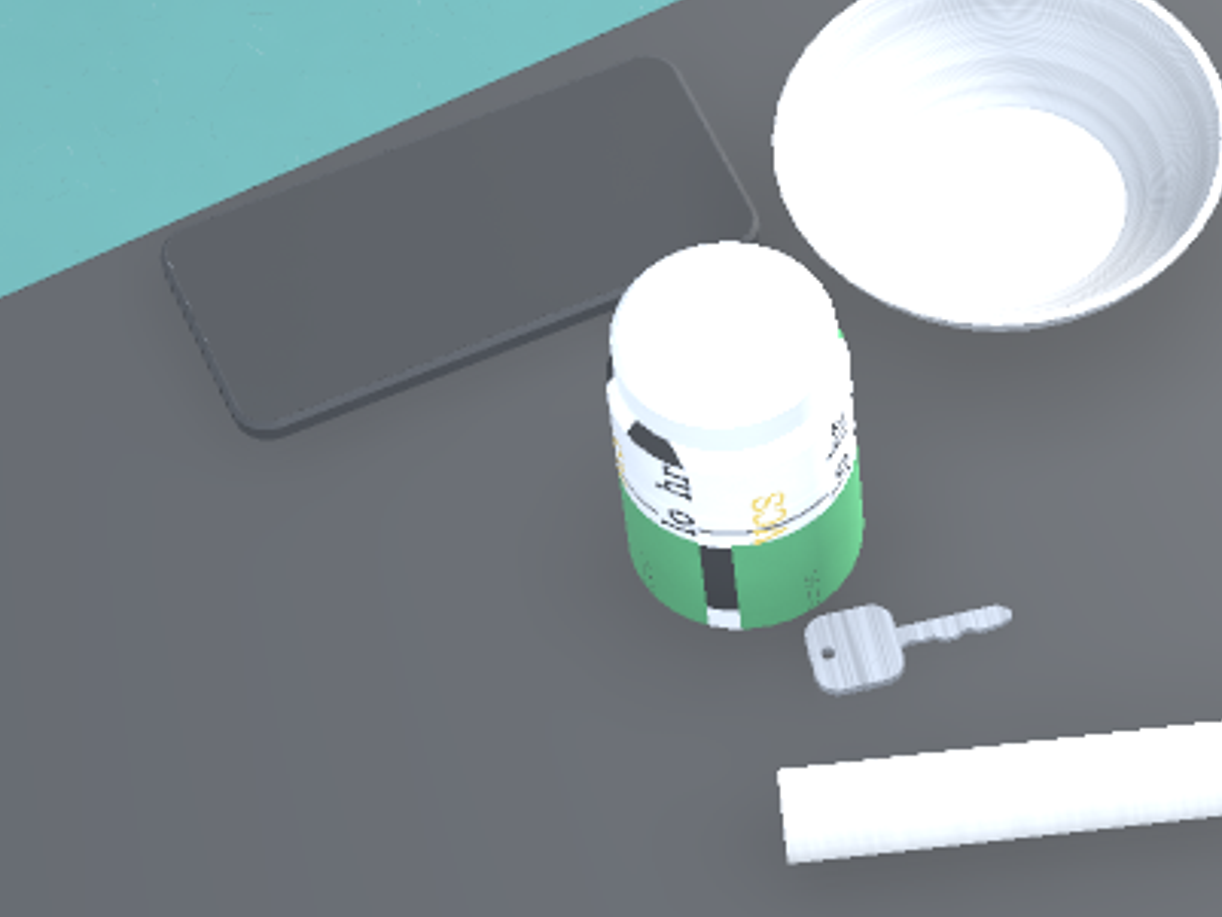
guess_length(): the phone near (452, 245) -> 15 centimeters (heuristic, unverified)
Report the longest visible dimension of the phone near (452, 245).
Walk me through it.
Depth ≈ 175.4 cm
Edges: (198, 345), (718, 144)
Size in pixels = sqrt((718 - 198)^2 + (345 - 144)^2) = 557 px
Focal length ≈ 6190 px
Actual size = depth * size in pixels / focal length = 175.4 * 557 / 6190 = 15.8 cm
